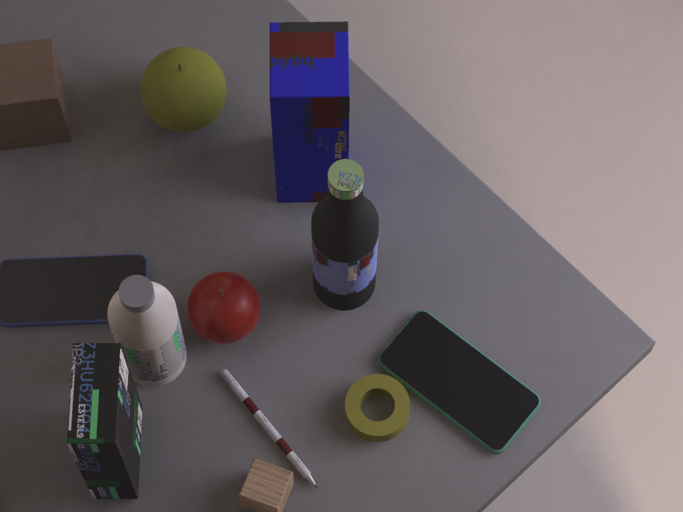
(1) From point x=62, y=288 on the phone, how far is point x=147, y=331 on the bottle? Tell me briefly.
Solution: approx 0.2m
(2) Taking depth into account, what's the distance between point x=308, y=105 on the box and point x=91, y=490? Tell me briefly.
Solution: Roughly 0.4m in a straight line.
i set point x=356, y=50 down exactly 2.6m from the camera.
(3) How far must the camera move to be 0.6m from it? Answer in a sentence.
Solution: Going by the figure you gave, it's 2m.
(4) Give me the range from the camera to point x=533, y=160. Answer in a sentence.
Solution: The camera is 2.5m from point x=533, y=160.
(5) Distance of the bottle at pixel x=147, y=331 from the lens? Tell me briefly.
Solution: 1.5m.
